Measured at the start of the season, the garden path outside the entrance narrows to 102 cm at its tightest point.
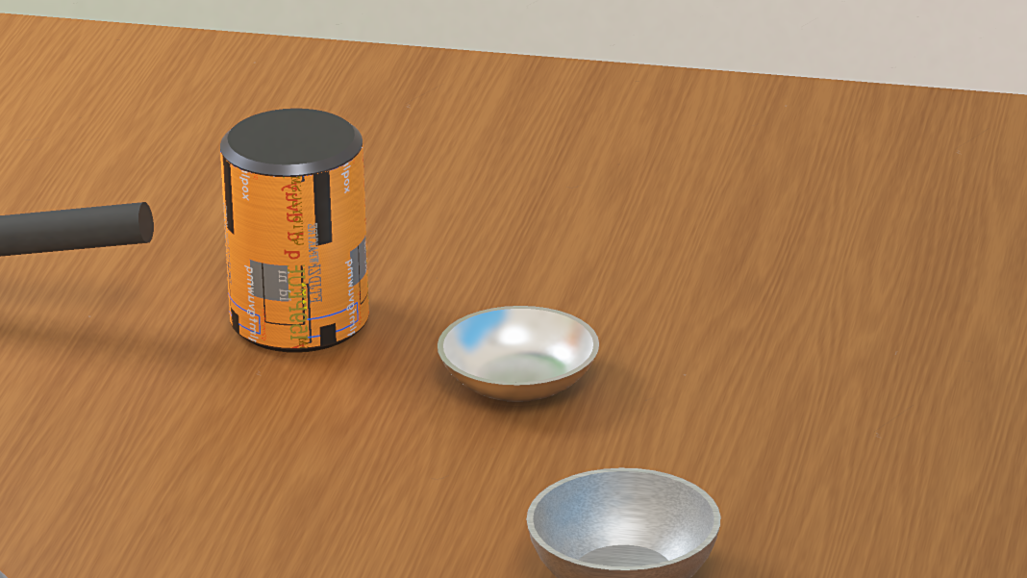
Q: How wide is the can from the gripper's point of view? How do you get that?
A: Depth ≈ 206.0 cm
Endpoints: (225, 233), (365, 227)
Size in pixels = √((365 − 225)² + (233 − 227)²) = 140 px
Focal length ≈ 3970 px
Physical size = depth × size in pixels ÷ focal length = 206.0 × 140 ÷ 3970 = 7.3 cm
